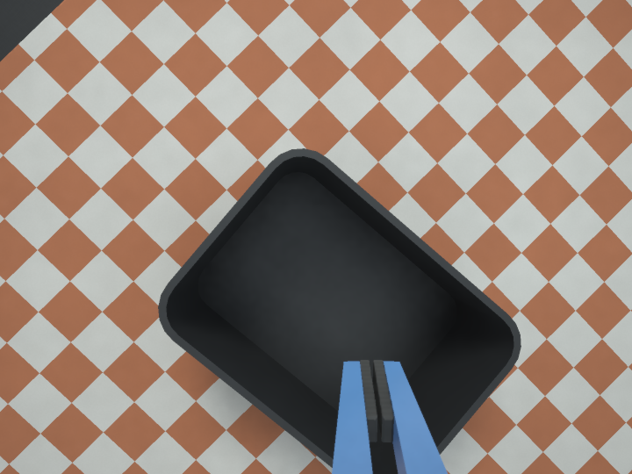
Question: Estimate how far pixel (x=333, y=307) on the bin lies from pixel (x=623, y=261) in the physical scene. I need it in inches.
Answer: 6 inches

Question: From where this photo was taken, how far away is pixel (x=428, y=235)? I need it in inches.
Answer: 10 inches

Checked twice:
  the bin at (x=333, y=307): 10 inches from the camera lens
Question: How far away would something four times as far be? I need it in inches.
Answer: 40 inches

